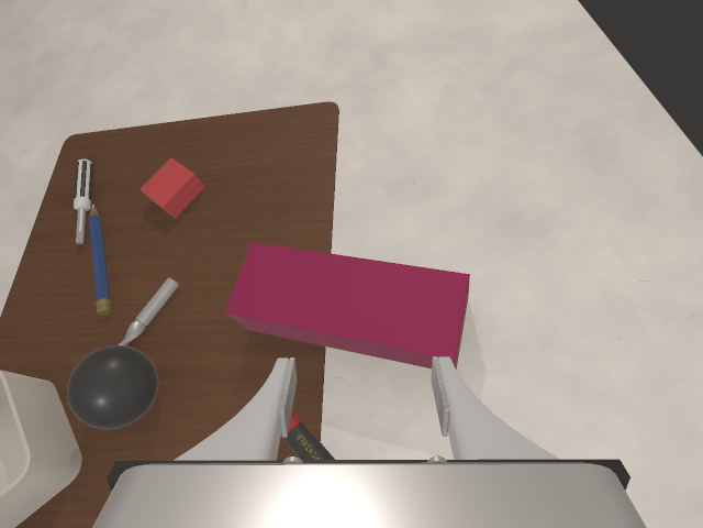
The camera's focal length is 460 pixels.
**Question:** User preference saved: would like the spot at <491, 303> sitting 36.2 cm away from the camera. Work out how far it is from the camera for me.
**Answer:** 31.9 cm

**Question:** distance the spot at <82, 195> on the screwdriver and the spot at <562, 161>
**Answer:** 42 cm

